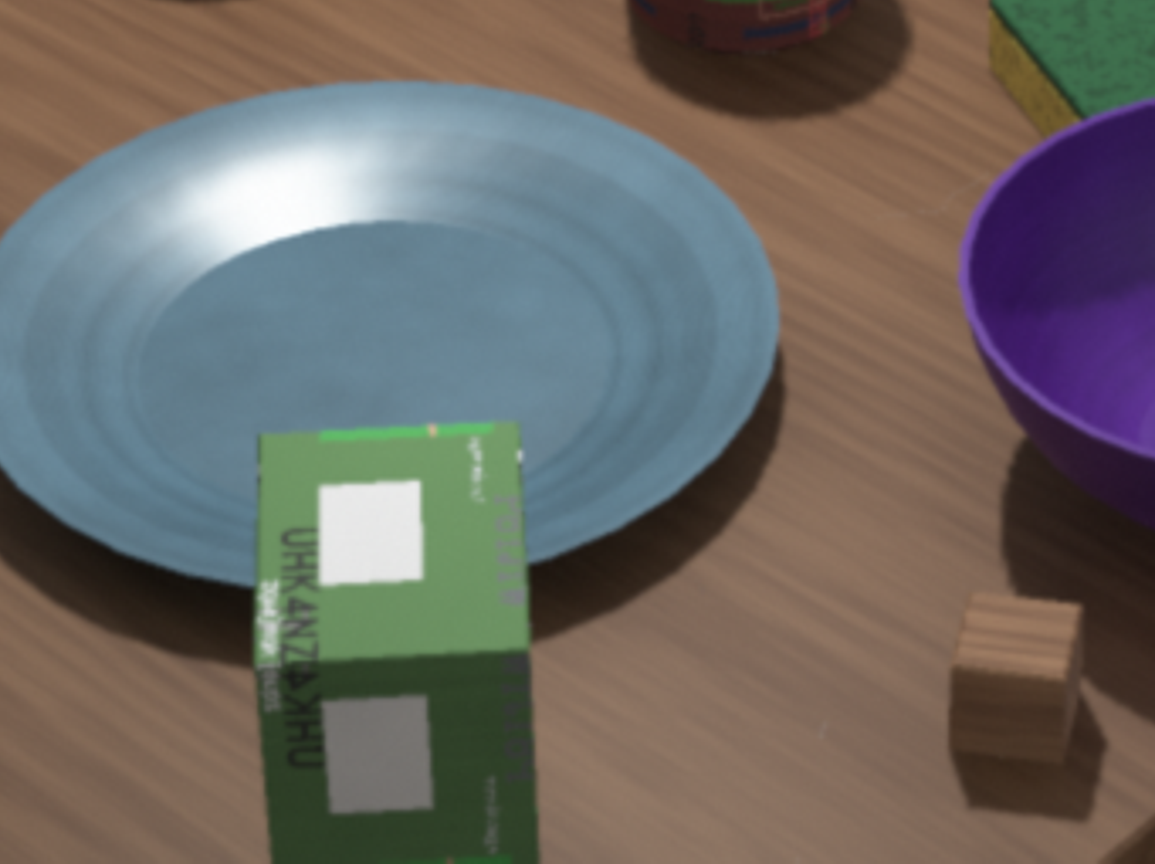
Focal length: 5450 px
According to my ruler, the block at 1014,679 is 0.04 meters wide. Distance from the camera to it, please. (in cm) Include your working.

Physical span: about 4.0 cm, as given
Opposite edges: (949, 670), (1077, 685)
Apparent span = sqrt((1077 - 949)^2 + (685 - 670)^2) = 129 px
Depth = focal length * physical span / apparent span = 5450 * 4.0 / 129 = 169.0 cm
